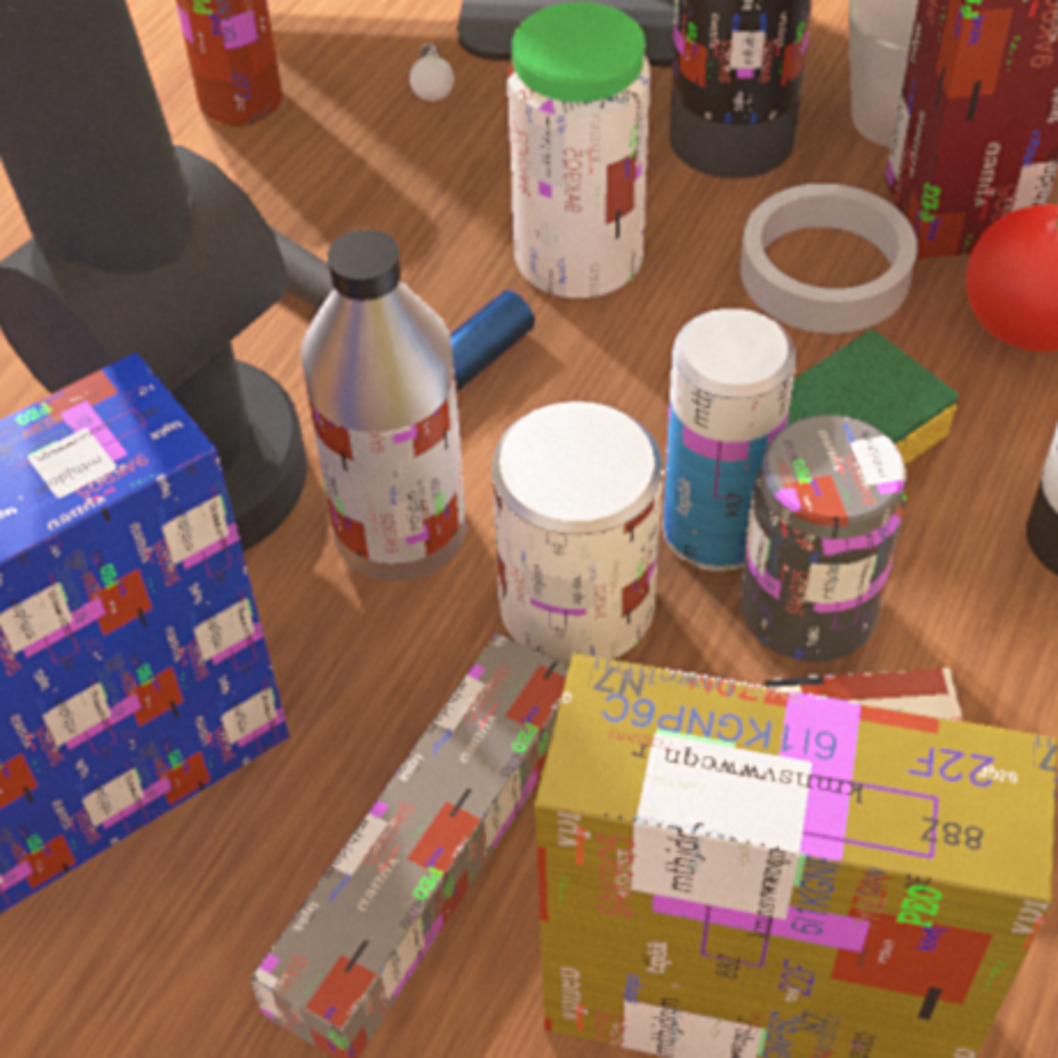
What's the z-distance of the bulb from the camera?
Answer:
I'd say 41.2 in.
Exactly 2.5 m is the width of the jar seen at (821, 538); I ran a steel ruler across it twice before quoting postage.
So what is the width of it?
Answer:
Roughly 2.5 in. The 2.5 m figure must have the wrong number or unit.
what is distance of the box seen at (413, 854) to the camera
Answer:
Somewhere near 27.7 in.
